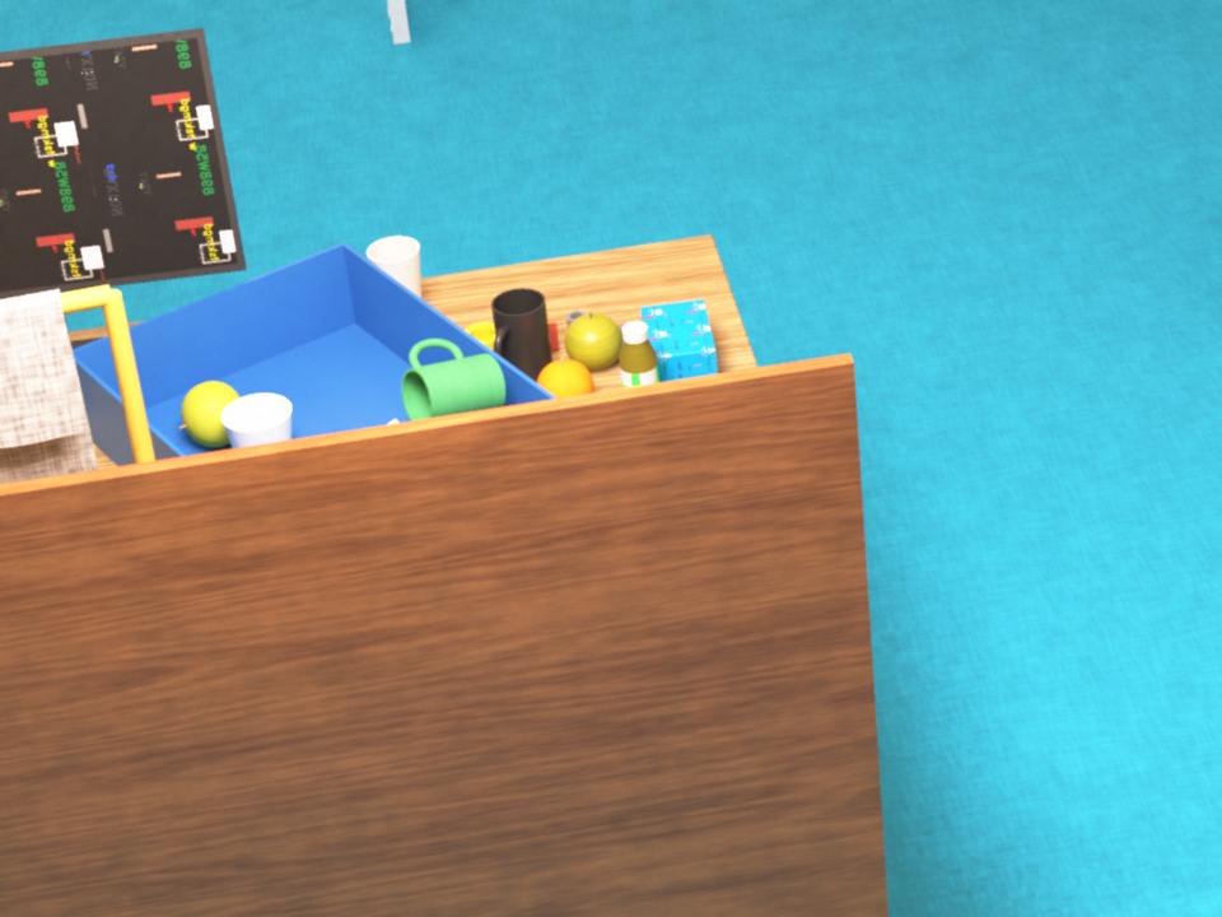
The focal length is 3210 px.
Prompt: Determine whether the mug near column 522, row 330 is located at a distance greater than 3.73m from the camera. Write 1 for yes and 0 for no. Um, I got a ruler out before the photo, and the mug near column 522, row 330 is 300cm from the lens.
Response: 0

